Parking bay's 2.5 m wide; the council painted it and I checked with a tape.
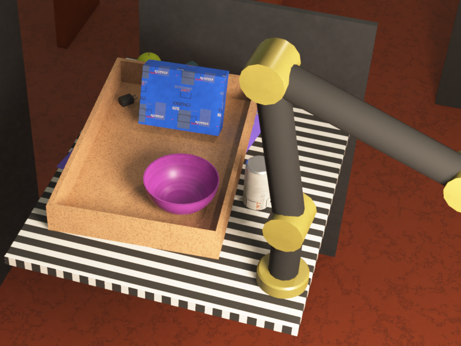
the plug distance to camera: 2.5 m
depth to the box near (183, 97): 2.4 m
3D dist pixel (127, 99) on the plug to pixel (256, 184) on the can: 0.5 m
